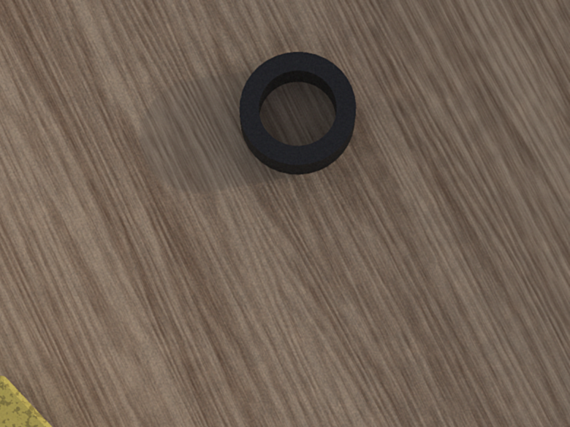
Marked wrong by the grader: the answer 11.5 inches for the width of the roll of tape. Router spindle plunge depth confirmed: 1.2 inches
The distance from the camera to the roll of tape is 40.9 inches.
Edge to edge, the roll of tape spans 1.9 inches.
